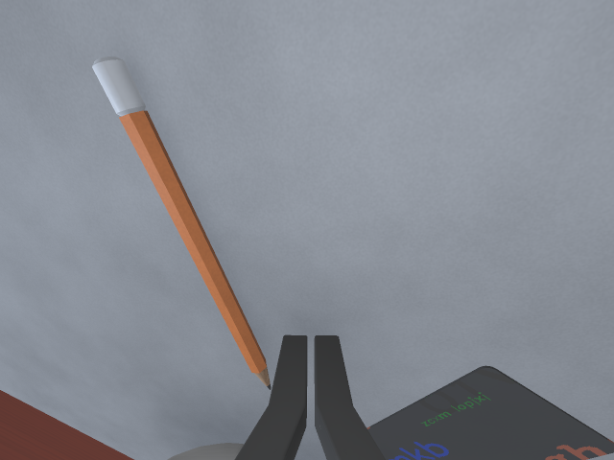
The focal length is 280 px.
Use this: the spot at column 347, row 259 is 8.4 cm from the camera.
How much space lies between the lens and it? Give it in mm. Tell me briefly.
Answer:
It's 84 mm.
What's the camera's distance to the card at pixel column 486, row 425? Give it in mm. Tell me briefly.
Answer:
102 mm.
